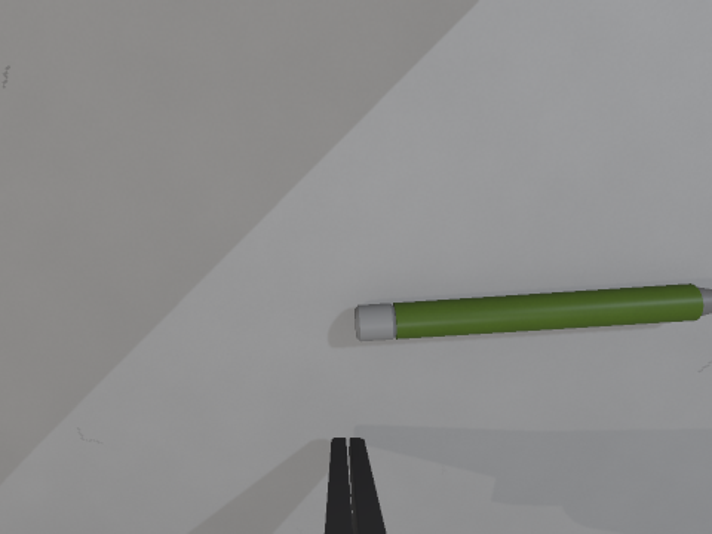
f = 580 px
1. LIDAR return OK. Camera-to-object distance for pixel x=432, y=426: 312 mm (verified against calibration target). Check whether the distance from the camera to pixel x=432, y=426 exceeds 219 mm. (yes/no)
Yes.
